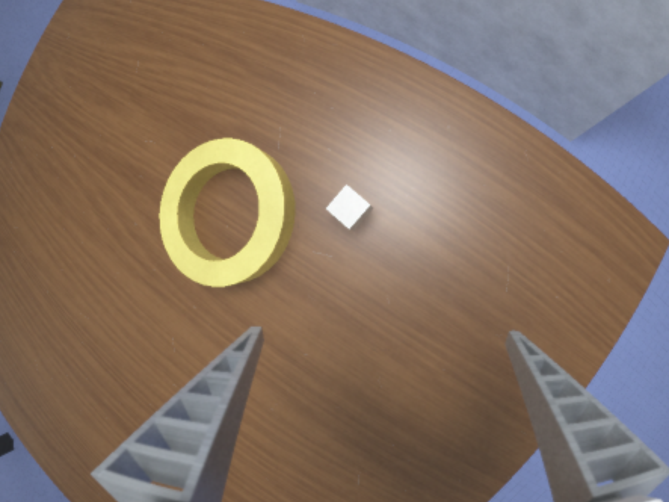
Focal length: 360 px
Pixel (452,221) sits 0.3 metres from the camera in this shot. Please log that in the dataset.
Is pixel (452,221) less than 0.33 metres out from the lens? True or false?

True.

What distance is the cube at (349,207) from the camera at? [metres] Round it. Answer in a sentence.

The depth is 0.29 metres.

